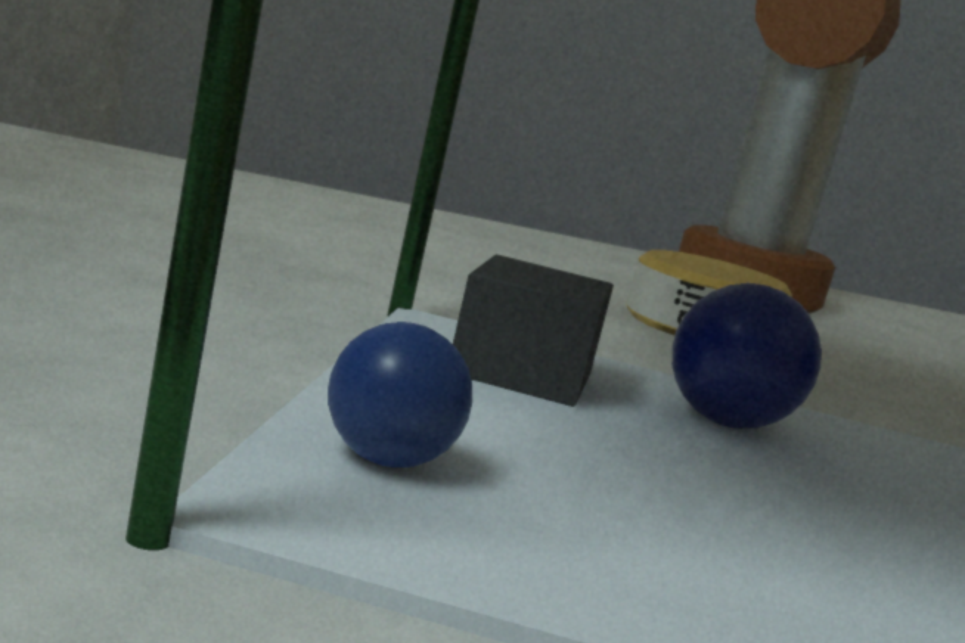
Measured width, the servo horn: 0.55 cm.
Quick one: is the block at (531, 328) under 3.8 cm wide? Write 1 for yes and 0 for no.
0
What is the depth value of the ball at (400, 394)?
37 cm
